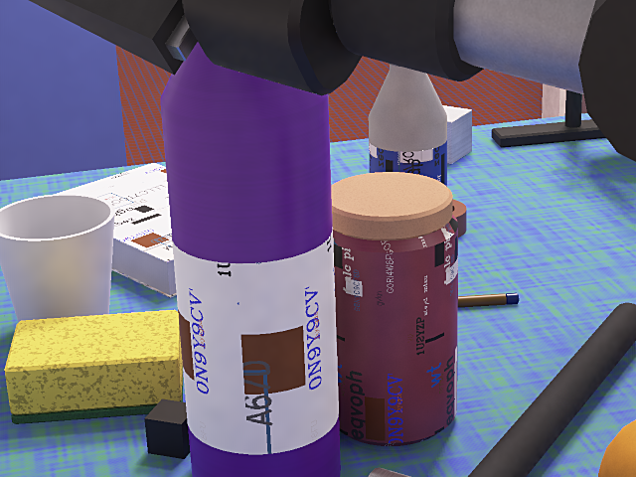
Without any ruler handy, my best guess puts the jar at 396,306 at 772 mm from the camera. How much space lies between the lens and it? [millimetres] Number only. 763
